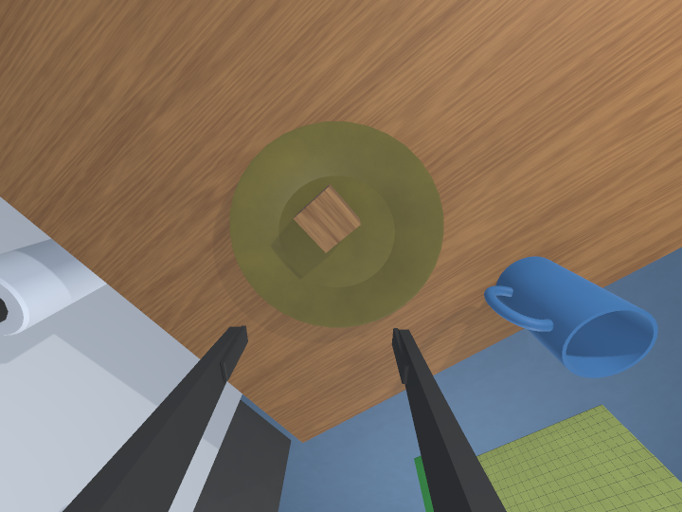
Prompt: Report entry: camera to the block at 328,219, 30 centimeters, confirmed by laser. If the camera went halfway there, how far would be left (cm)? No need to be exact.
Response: 15 centimeters

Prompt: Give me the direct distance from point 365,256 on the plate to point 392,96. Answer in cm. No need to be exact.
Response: Approximately 19 centimeters

